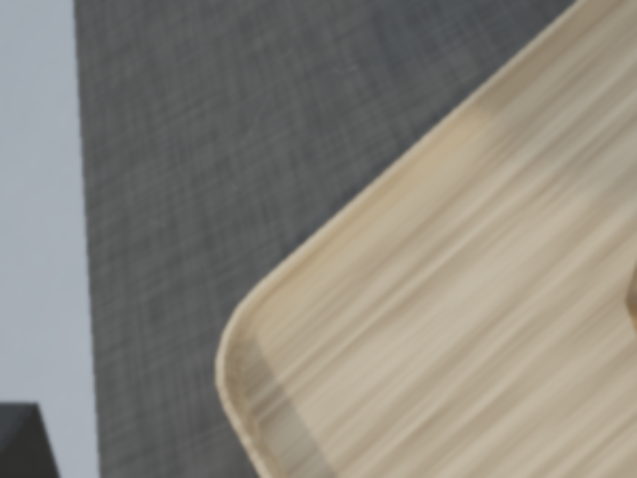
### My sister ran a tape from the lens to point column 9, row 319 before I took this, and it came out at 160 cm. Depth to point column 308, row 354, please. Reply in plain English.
18.1 cm.

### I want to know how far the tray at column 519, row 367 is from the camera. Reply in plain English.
It's 15.1 cm away.

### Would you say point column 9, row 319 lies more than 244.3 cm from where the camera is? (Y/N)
N.

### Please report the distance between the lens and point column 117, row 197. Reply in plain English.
Depth: 25.5 cm.

